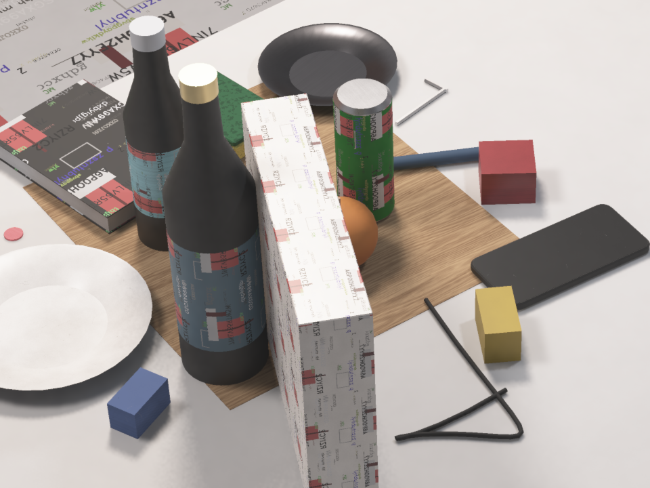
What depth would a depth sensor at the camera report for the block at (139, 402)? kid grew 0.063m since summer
1.74m.
